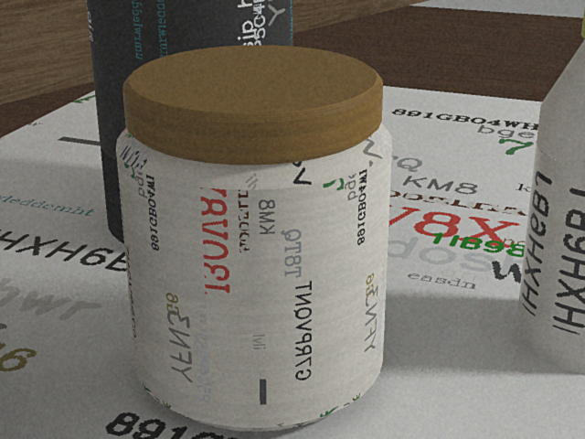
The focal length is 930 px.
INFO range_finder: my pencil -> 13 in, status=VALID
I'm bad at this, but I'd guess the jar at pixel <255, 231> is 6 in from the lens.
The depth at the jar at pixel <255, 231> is 10 in.
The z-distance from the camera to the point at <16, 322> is 14 in.
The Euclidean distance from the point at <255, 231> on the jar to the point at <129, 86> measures 2 in.
